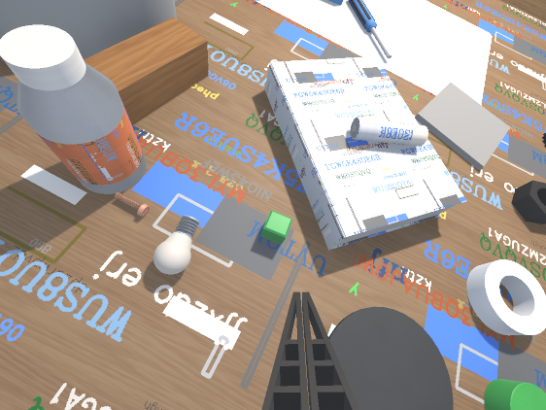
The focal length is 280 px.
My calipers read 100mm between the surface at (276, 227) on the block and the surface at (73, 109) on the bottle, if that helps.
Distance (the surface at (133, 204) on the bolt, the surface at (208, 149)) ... 56mm
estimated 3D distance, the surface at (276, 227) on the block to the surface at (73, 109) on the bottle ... 100mm
